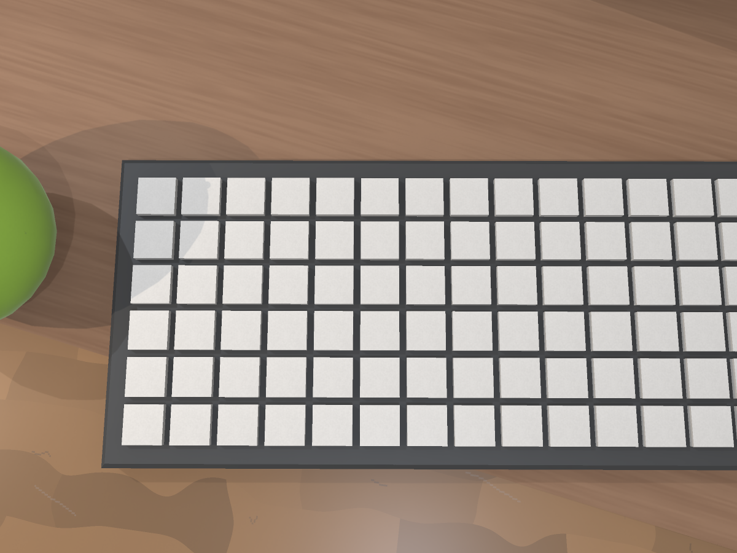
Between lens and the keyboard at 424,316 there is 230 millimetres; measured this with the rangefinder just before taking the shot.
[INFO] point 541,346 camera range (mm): 231
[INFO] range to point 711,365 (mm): 227
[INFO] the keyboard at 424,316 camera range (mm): 230
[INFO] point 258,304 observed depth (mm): 233
